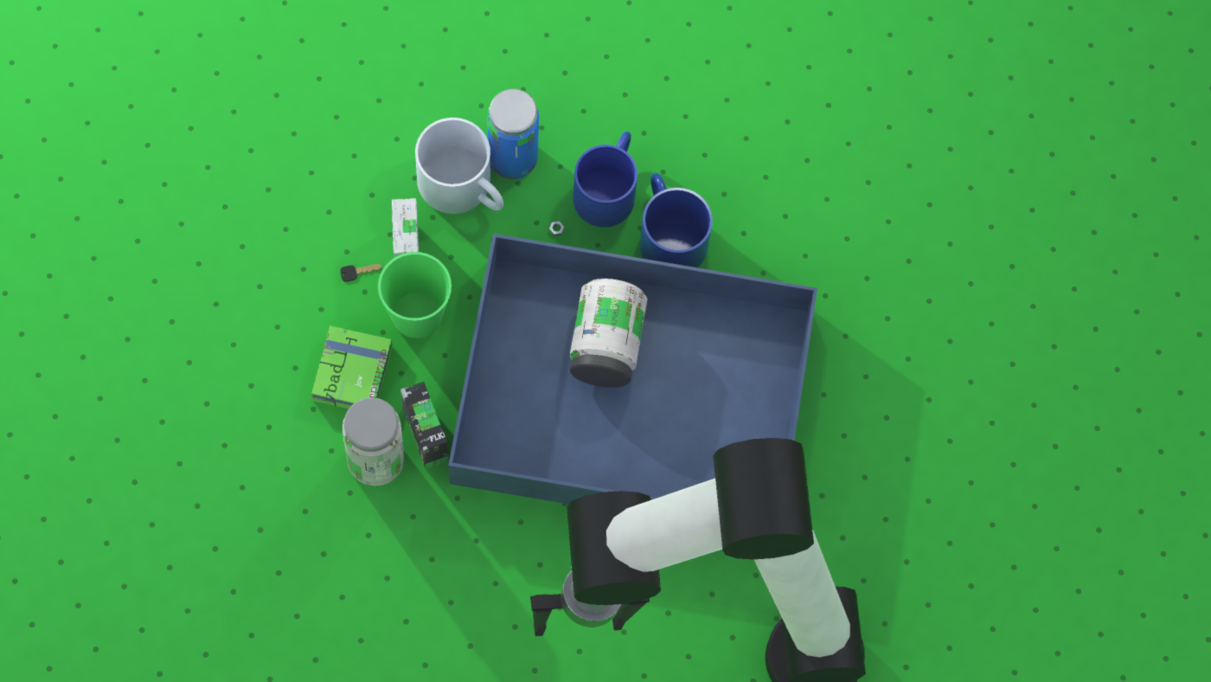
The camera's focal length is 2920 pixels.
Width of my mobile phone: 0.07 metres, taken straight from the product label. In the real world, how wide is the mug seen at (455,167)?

0.09 metres.

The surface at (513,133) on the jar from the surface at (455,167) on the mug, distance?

0.16 metres.

